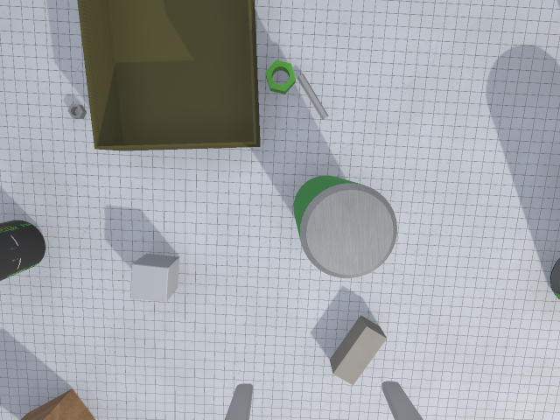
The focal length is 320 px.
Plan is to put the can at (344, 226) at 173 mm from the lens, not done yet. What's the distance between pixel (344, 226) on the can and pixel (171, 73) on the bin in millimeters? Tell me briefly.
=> From pixel (344, 226) on the can to pixel (171, 73) on the bin it is 229mm.
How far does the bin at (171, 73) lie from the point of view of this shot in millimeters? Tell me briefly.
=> Along the camera's viewing axis, the bin at (171, 73) is 309mm out.
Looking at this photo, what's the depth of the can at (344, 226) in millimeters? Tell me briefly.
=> The z-distance from the camera to the can at (344, 226) is 210mm.
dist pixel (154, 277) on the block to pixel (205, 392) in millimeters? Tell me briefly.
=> The segment joining pixel (154, 277) on the block and pixel (205, 392) has a length of 160mm.
